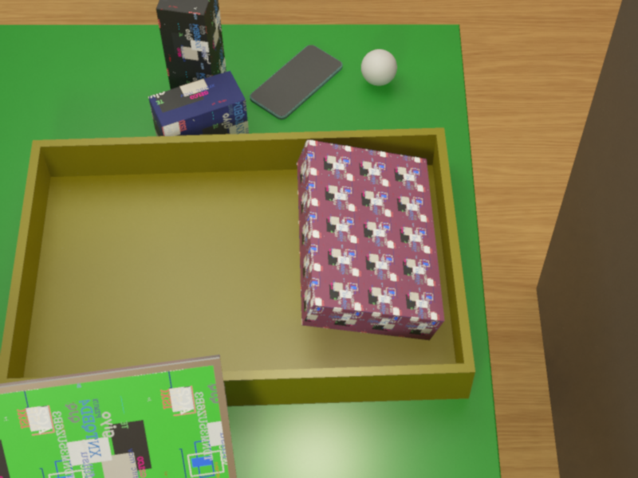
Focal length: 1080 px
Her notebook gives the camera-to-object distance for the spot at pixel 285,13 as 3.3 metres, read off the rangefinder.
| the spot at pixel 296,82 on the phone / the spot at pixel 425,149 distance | 0.3 metres |
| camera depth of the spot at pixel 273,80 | 1.9 metres |
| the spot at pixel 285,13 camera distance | 3.3 metres |
